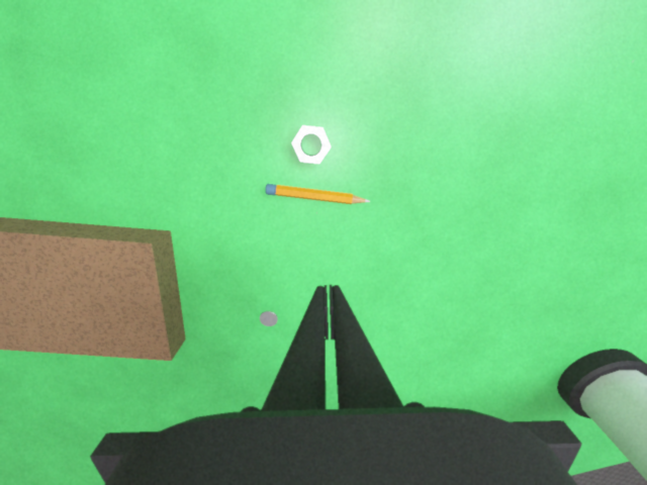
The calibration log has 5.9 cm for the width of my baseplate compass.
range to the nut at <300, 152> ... 20.9 cm
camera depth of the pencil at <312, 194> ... 22.7 cm
